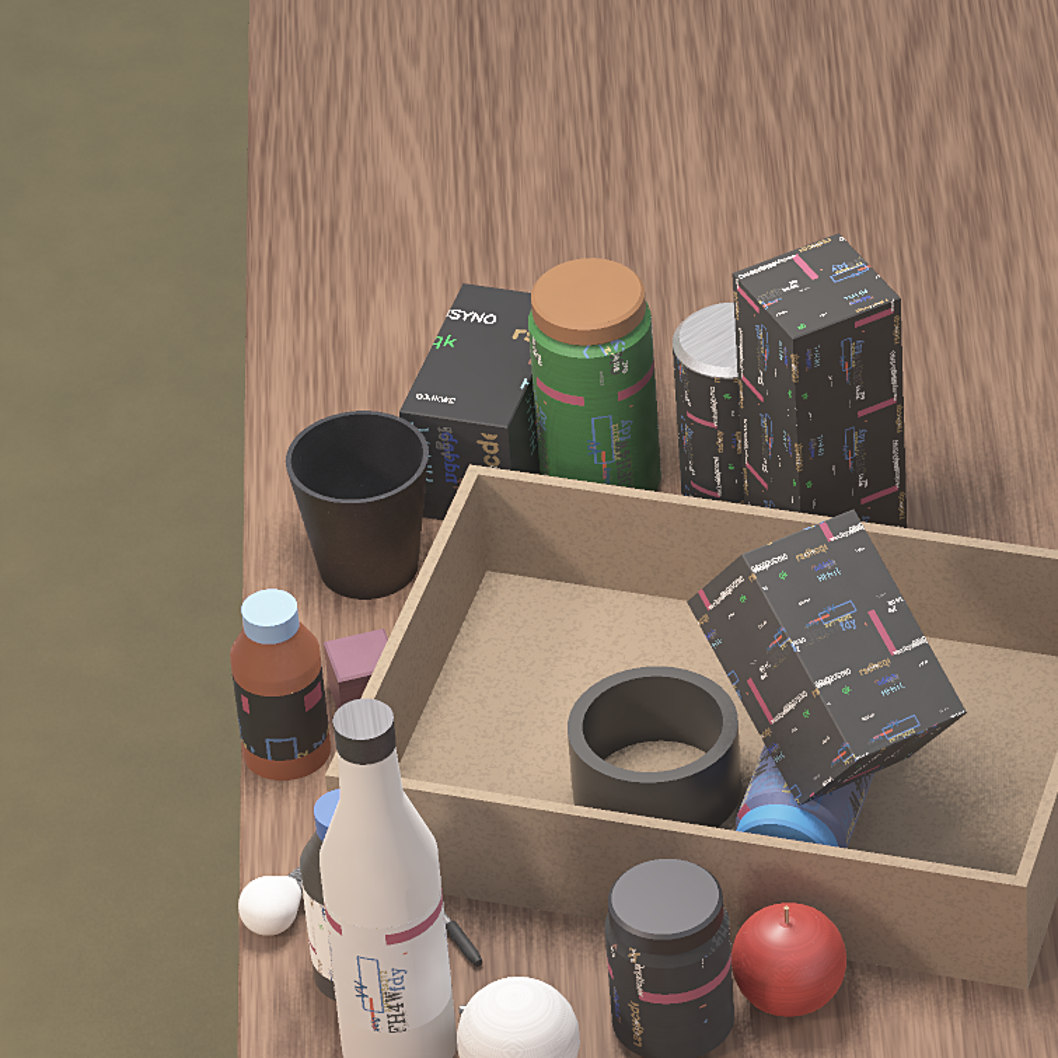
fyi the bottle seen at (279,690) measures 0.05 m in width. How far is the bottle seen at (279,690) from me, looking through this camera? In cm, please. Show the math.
Real size = 5.0 cm (from the question)
Opposite edges: (234, 690), (323, 679)
Apparent size = sqrt((323 - 234)**2 + (690 - 679)**2) = 90 px
Focal length ~ 5810 px
Depth = focal length * real size / apparent size = 5810 * 5.0 / 90 = 322.8 cm
